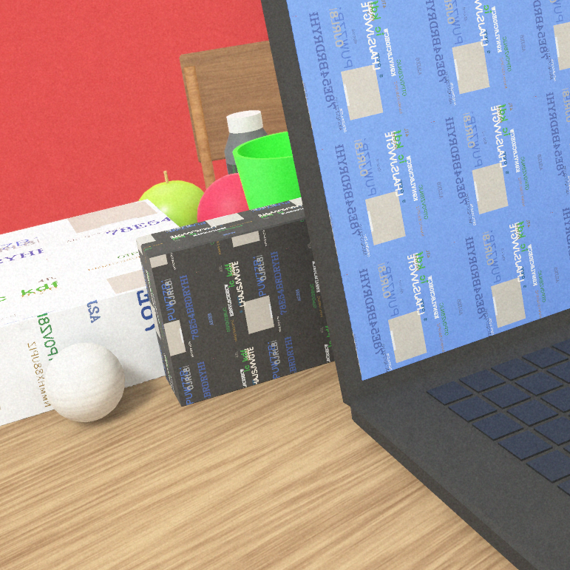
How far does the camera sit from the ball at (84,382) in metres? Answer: 0.451m
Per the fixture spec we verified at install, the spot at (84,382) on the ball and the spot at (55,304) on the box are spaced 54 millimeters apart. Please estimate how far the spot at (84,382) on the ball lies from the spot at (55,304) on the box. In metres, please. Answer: 0.054m
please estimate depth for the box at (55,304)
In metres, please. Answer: 0.446m
